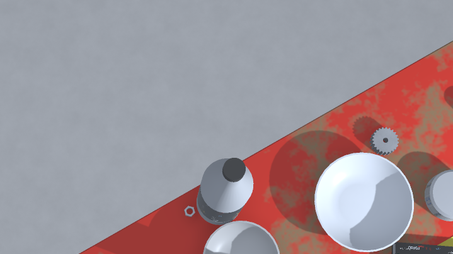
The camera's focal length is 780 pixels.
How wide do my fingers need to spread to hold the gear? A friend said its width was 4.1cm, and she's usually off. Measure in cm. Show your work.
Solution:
Distance from the camera ~ 134.7 cm
Endpoints: (373, 149), (395, 132)
Span in pixels = sqrt((395 - 373)**2 + (149 - 132)**2) = 28 px
Actual span = distance from the camera * span in pixels / focal length = 134.7 * 28 / 780 = 4.8 cm
